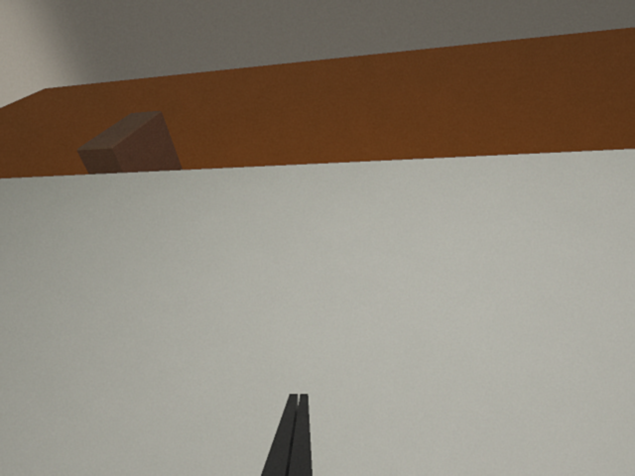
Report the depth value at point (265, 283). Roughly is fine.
roughly 34 centimetres
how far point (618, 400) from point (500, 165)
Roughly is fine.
roughly 28 centimetres
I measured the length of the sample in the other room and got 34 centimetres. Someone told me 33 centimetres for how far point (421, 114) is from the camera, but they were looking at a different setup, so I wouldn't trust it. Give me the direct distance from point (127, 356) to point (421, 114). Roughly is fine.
roughly 257 centimetres
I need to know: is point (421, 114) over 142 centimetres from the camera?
yes
